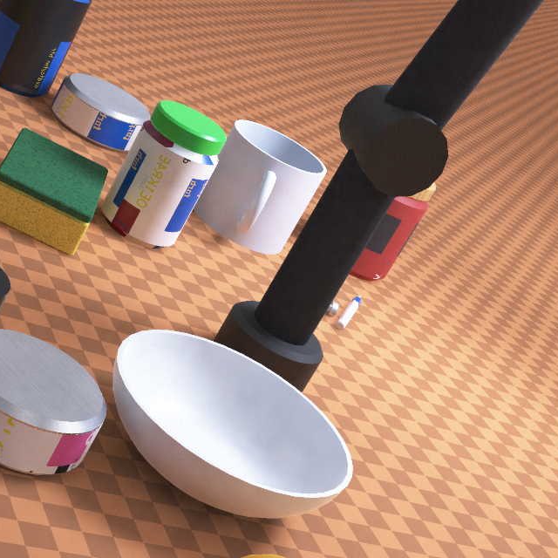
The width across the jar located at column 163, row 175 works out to 6.1 cm.
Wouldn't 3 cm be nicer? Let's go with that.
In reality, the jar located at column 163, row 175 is 6.1 cm wide.
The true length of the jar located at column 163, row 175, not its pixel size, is 10.7 cm.
